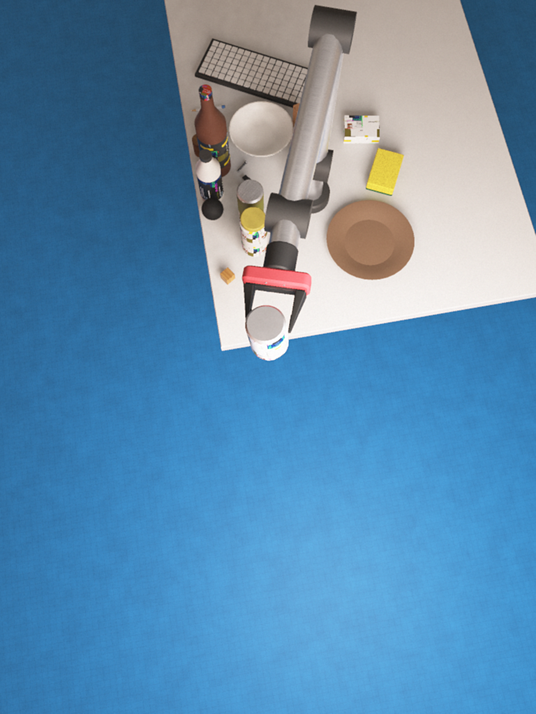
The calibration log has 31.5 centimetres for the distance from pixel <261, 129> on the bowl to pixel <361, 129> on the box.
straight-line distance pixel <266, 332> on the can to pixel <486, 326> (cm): 180.7
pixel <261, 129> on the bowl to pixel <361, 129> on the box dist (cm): 31.5
